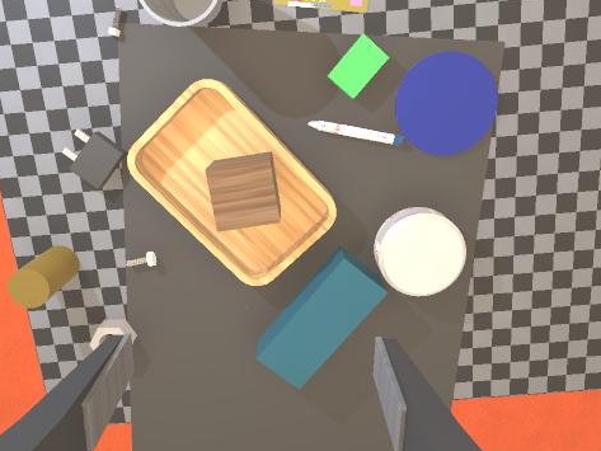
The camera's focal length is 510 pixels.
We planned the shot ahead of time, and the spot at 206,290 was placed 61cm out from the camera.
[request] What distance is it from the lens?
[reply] The camera is 61cm from the spot at 206,290.
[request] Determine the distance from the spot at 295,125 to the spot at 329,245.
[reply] Straight line: 14.4cm.
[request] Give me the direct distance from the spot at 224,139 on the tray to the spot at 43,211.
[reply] It comes to 22.5cm.
